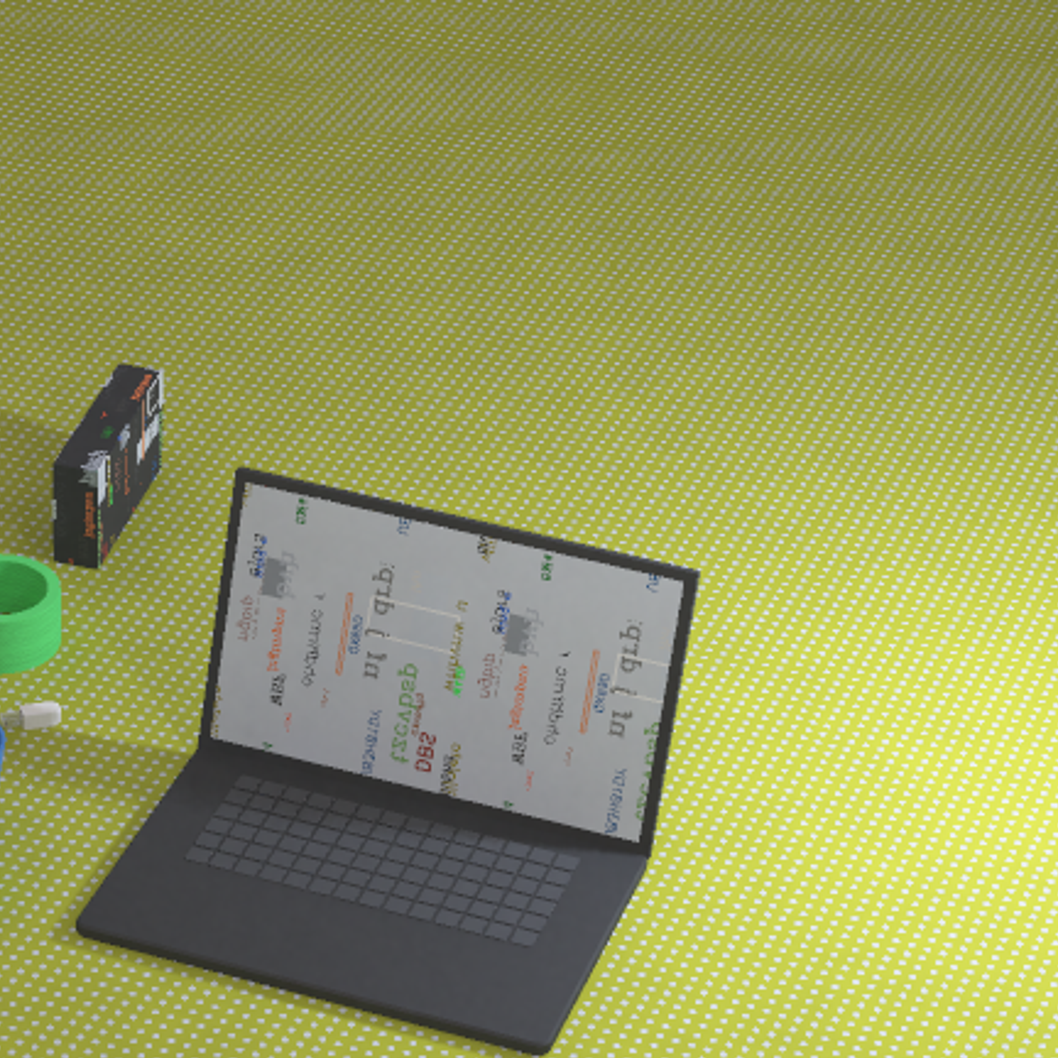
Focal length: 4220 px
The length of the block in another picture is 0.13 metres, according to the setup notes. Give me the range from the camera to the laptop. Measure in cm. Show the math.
Physical span ≈ 34.9 cm
Opposite edges: (204, 705), (654, 823)
Span in the image = √((654 − 204)² + (823 − 705)²) = 465 px
Depth = focal length × physical span / span in the image = 4220 × 34.9 / 465 = 316.7 cm
